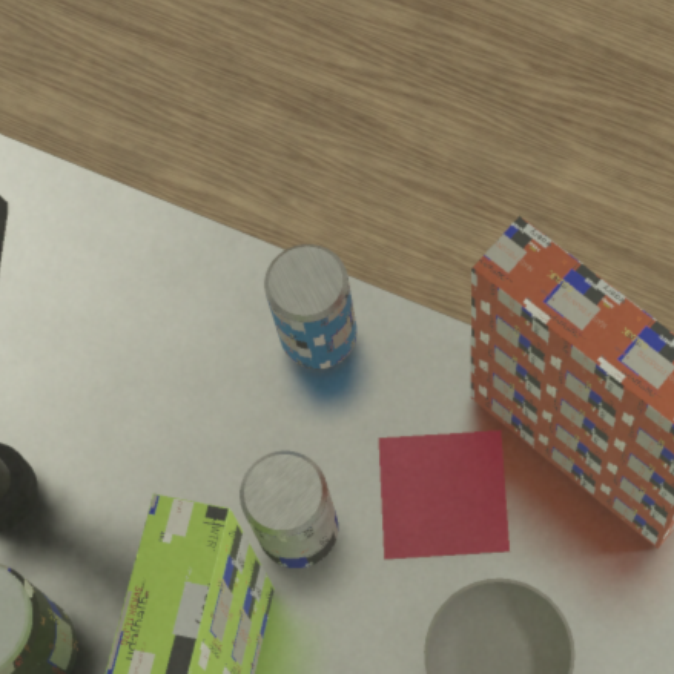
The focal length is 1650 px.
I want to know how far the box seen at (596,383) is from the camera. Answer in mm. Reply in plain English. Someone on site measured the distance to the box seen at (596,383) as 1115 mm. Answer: The scene depth at the box seen at (596,383) is 1115 mm.
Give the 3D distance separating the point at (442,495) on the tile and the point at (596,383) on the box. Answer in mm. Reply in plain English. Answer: In the real scene, the point at (442,495) on the tile and the point at (596,383) on the box are separated by 277 mm, point to point.
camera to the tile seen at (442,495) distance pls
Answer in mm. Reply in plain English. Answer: Measured from the camera, the tile seen at (442,495) is 1349 mm away.
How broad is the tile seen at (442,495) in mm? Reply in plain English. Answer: For the tile seen at (442,495), the width is 101 mm.
